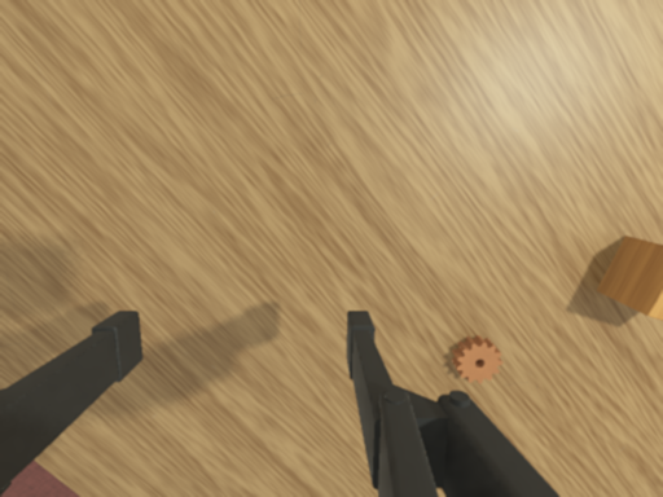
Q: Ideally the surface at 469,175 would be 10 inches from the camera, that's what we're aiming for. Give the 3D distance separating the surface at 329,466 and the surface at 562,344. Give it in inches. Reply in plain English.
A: It's about 6.7 inches.
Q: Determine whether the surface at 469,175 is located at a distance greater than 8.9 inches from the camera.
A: no
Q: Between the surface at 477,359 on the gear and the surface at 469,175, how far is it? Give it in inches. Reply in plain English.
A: That's roughly 4.3 inches.
